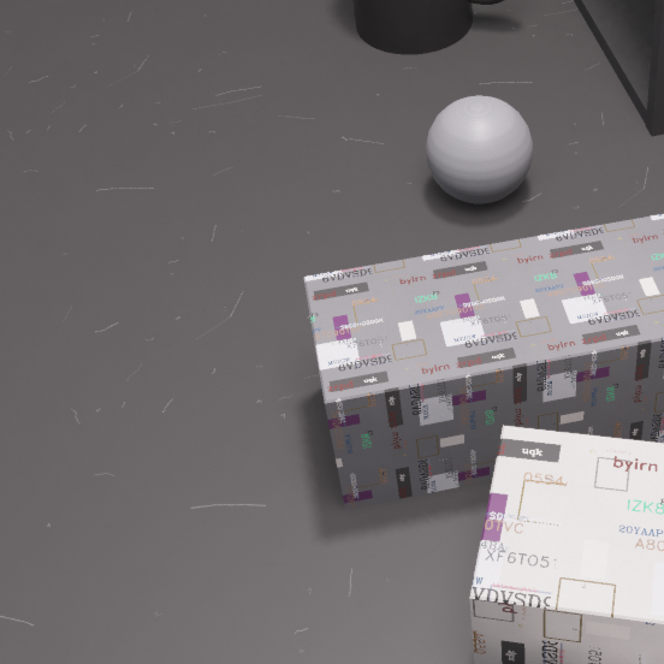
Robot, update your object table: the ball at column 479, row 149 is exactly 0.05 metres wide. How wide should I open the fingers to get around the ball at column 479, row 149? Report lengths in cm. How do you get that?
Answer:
Actual span ≈ 5.0 cm (from the question)
No estimate is needed, so the answer is 5.0 cm.
